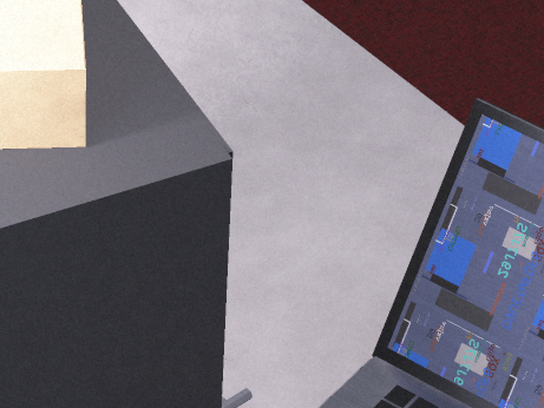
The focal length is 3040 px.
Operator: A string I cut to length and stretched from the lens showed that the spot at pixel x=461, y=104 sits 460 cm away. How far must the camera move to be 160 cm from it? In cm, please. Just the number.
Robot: 300
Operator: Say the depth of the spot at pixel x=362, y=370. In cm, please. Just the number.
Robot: 283
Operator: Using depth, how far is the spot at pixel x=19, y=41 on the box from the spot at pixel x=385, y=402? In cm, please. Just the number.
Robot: 71
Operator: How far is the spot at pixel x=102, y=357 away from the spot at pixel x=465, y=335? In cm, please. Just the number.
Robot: 57
